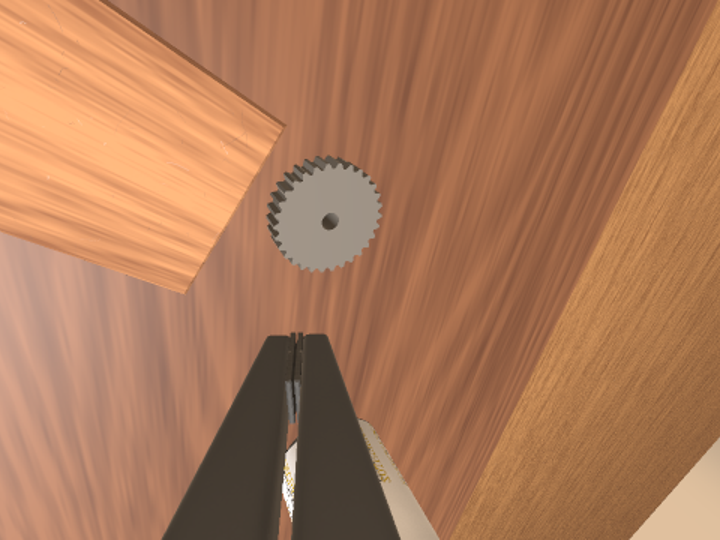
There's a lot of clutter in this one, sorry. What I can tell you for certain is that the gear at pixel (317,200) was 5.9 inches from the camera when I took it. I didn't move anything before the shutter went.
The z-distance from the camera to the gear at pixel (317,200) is 5.9 inches.
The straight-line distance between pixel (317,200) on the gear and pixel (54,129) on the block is 3.7 inches.
